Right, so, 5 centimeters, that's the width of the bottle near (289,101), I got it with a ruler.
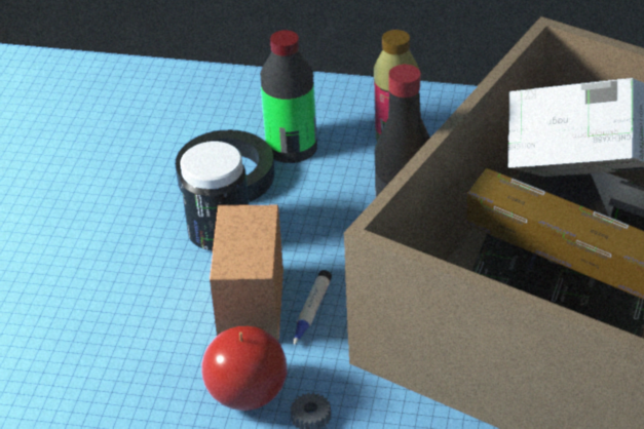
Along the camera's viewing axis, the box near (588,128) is 115 centimeters out.
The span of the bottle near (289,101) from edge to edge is 5 centimeters.
